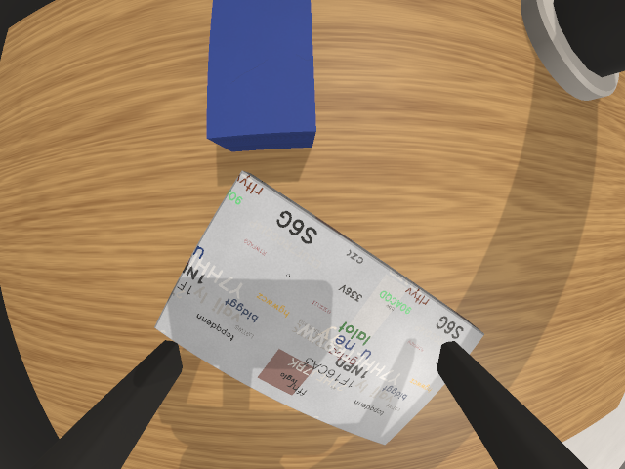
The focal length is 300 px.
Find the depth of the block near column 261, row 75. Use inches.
4

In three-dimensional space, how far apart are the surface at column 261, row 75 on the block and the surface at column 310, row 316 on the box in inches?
4

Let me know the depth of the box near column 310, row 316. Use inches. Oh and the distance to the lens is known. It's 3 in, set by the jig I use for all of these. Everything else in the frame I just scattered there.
3

